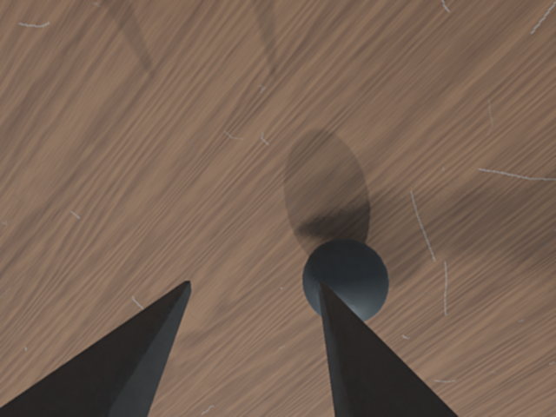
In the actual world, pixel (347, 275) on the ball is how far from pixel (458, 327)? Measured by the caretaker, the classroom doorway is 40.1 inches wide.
around 3.8 inches
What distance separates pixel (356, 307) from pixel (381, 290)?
around 0.5 inches
